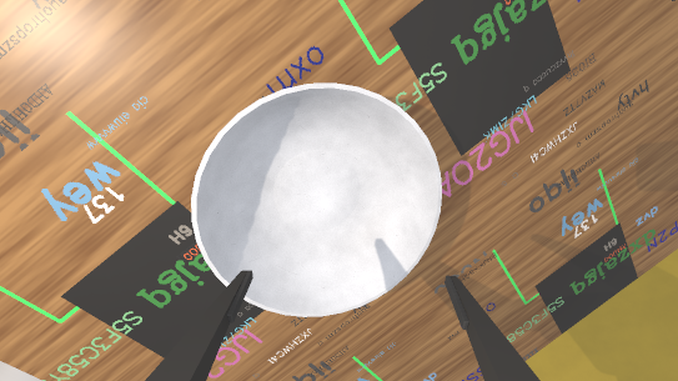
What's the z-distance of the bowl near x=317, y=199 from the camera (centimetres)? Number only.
26

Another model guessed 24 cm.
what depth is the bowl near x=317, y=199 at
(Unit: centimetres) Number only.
26

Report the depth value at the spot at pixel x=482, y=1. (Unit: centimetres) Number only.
23.8

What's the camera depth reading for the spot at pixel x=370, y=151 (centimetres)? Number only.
24.8

